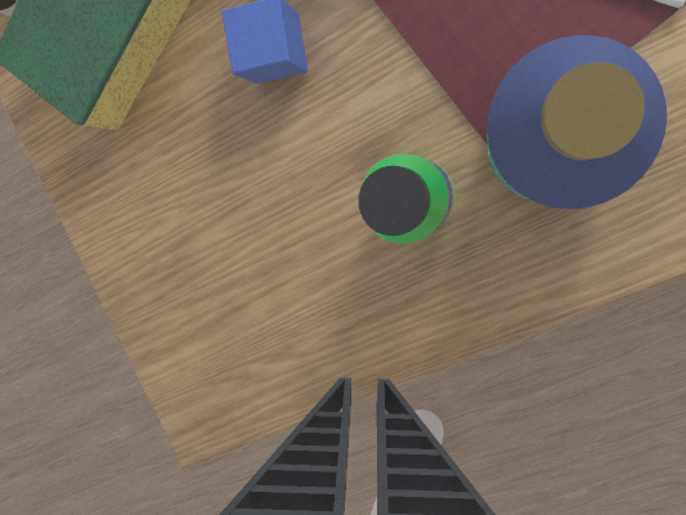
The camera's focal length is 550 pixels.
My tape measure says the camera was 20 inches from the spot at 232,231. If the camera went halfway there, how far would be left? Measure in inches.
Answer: It works out to 10 inches.
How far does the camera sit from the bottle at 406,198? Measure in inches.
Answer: Depth: 12.9 inches.
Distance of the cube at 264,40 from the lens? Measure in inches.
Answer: The depth is 16.9 inches.
